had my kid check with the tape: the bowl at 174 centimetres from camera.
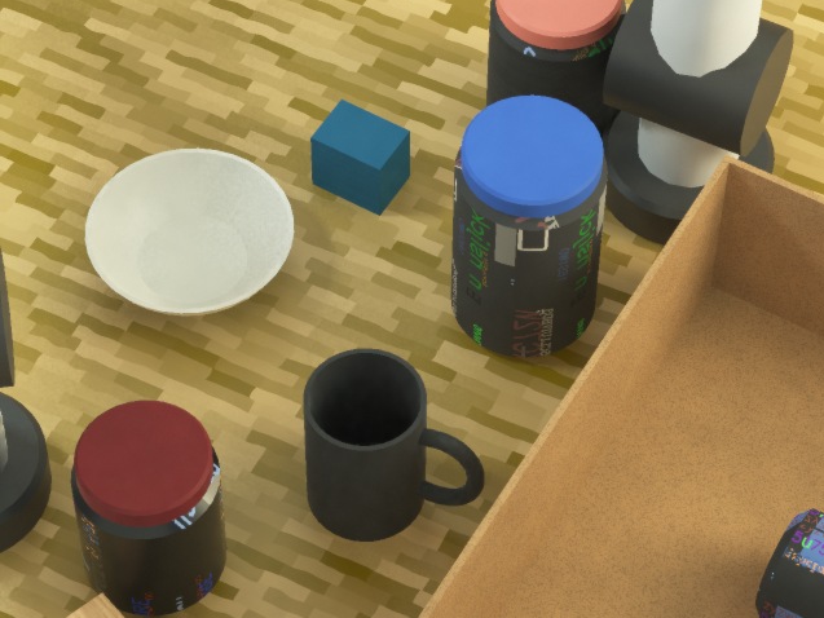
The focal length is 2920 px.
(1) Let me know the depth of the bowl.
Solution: 174 centimetres
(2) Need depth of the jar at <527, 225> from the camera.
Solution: approximately 159 centimetres
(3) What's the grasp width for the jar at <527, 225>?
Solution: approximately 8 centimetres
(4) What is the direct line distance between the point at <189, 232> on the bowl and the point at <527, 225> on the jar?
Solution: approximately 25 centimetres
